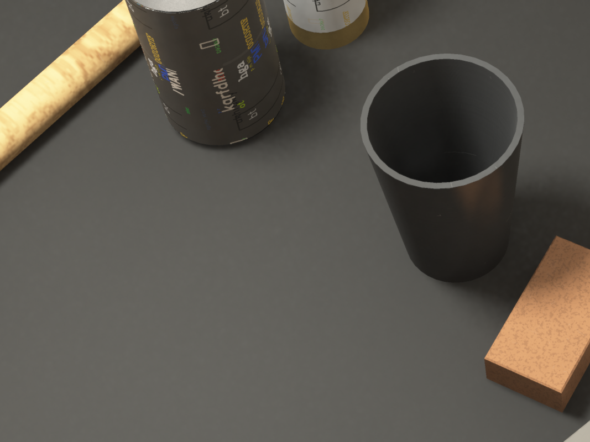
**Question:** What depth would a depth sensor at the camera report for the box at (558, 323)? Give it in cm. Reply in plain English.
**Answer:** About 84.4 cm.

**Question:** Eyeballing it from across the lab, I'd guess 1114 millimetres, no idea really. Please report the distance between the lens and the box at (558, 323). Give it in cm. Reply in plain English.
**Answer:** Maybe 84.4 cm.

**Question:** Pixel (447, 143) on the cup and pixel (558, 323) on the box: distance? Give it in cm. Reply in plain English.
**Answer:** The distance is about 10.5 cm.

